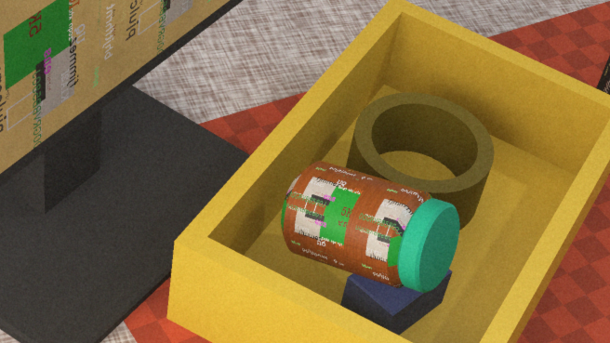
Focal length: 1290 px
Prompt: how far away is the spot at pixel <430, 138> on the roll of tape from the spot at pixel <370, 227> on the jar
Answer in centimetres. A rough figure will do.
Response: 18 cm

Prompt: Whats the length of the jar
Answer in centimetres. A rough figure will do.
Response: 11 cm

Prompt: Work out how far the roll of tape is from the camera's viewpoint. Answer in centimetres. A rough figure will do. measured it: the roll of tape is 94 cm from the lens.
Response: 94 cm

